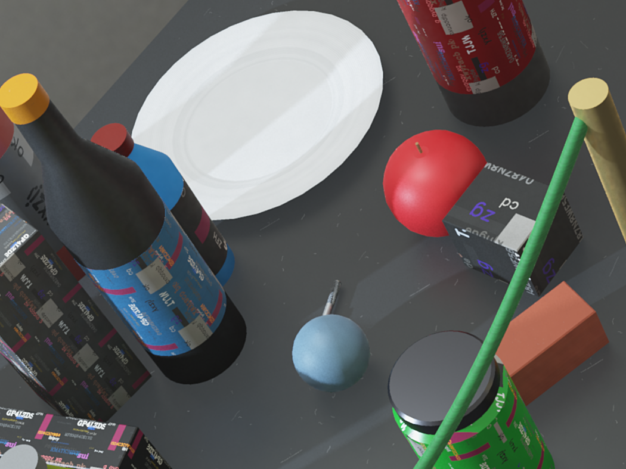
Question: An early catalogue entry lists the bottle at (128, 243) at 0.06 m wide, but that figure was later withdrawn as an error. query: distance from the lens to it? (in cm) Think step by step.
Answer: Actual size ~ 7.4 cm
Opposite edges: (74, 258), (157, 193)
Size in the image = sqrt((157 - 74)**2 + (258 - 193)**2) = 105 px
Focal length ~ 1860 px
Distance from the camera = focal length * actual size / size in the image = 1860 * 7.4 / 105 = 131.1 cm
